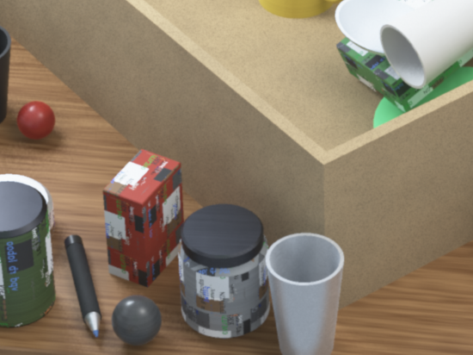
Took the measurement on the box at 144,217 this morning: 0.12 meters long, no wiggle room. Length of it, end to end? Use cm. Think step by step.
True size ≈ 12.0 cm (your figure)
So the length is 12.0 cm.
